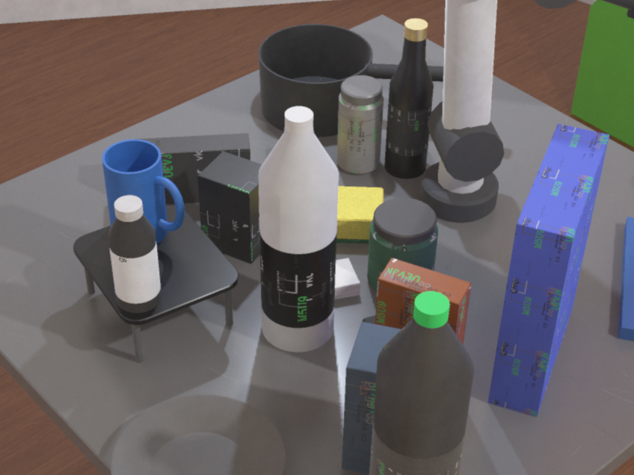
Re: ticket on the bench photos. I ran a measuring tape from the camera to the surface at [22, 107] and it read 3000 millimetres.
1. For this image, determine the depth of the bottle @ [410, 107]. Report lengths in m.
Seen from the camera, the bottle @ [410, 107] lies at a depth of 1.47 m.
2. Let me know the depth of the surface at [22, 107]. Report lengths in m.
The surface at [22, 107] is at a depth of 3 m.
